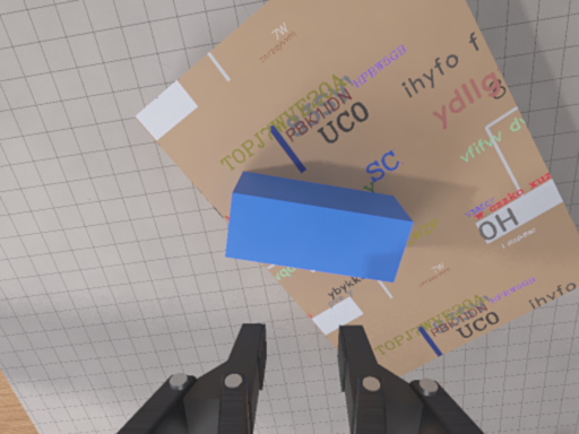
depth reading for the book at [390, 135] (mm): 175
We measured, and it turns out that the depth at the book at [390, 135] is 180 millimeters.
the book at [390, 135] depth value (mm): 180
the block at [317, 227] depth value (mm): 161
